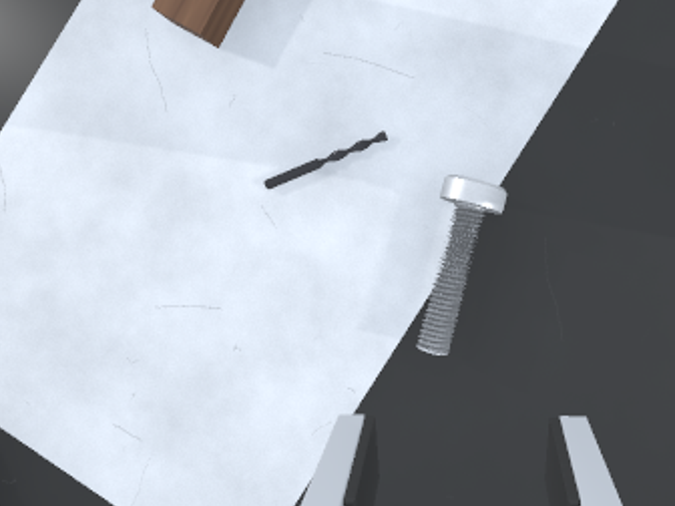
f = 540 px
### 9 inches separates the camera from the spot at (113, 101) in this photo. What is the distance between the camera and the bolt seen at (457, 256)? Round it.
7 inches.

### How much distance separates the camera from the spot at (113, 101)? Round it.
9 inches.

